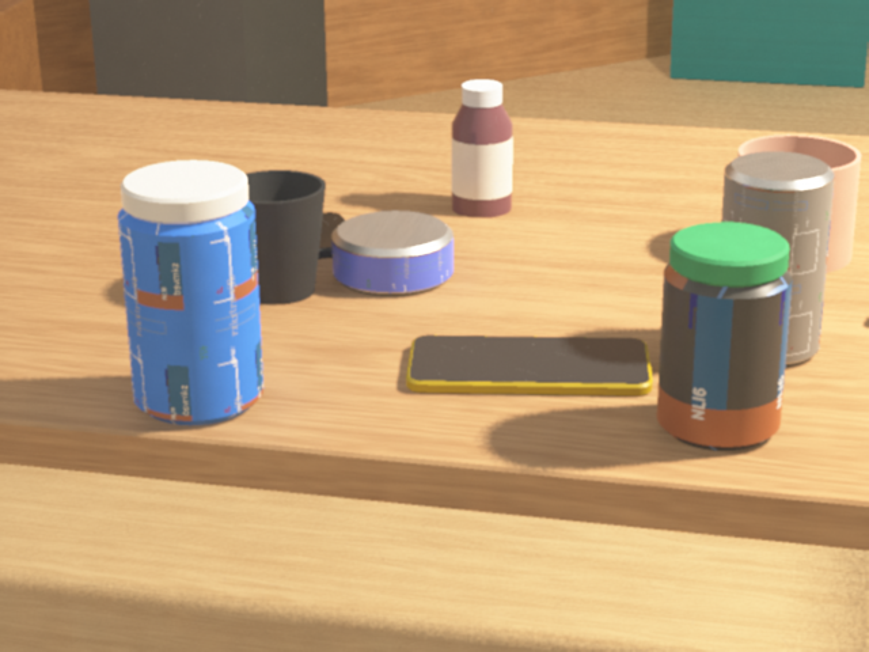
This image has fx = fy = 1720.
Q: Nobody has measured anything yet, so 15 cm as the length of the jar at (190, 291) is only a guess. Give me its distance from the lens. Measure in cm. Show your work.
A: Physical size ≈ 15.3 cm
Opposite edges: (183, 160), (197, 423)
Size in the image = √((197 − 183)² + (423 − 160)²) = 263 px
Distance = focal length × physical size / size in the image = 1720 × 15.3 / 263 = 100.1 cm
